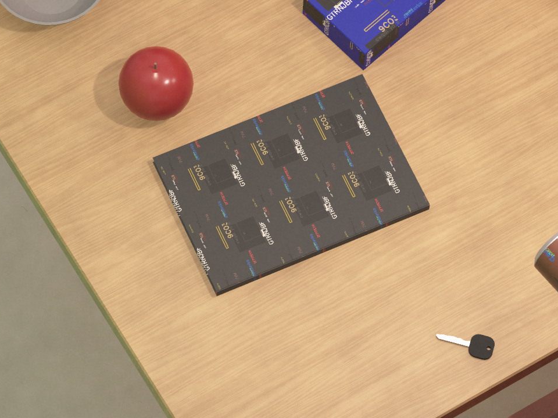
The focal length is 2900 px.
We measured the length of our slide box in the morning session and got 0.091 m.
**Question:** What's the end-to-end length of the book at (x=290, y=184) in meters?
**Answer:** Around 0.23 m

